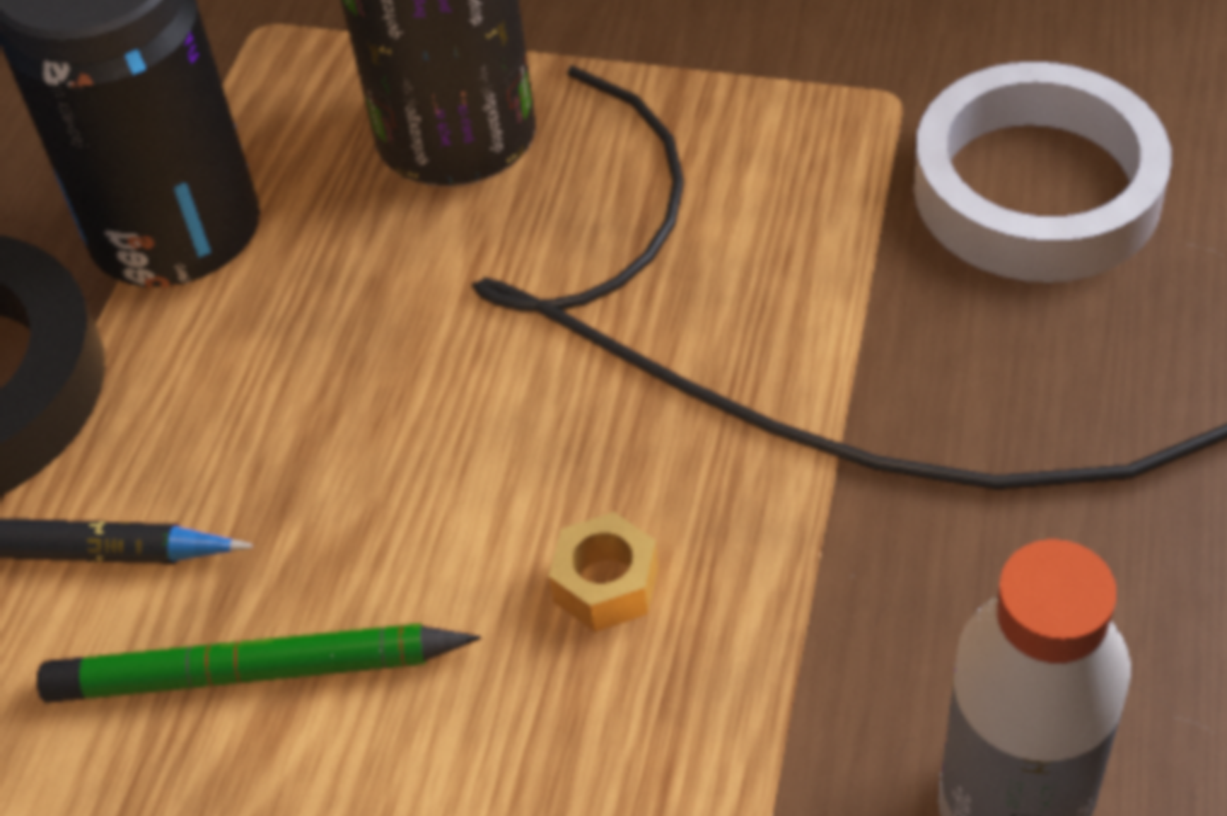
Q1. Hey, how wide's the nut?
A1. 3.5 cm.

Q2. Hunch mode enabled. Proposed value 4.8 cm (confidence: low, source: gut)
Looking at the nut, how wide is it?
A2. 3.5 cm.

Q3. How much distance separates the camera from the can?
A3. 67.9 cm.

